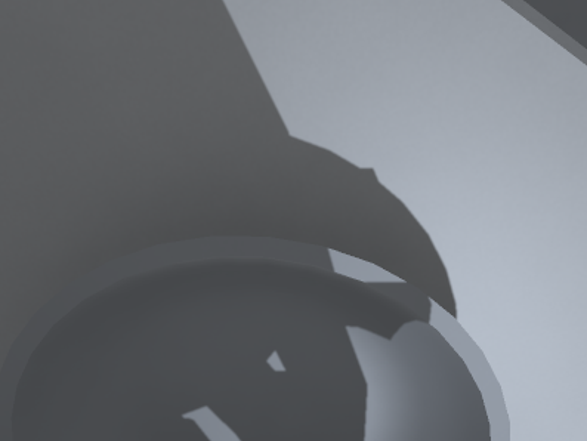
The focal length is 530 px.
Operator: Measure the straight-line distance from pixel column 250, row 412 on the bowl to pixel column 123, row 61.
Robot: 0.064 m
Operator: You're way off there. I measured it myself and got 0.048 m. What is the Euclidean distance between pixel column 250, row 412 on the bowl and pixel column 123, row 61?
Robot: 0.048 m
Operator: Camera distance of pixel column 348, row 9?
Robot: 0.057 m
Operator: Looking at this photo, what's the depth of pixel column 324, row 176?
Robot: 0.064 m
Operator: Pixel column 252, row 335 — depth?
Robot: 0.069 m
